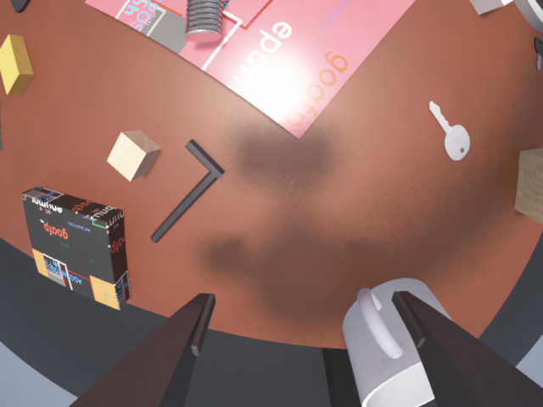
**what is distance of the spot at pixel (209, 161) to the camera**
148 mm

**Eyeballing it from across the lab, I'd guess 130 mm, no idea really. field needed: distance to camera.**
148 mm

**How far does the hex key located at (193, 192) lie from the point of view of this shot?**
155 mm

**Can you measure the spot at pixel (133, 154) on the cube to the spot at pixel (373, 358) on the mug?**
202 mm

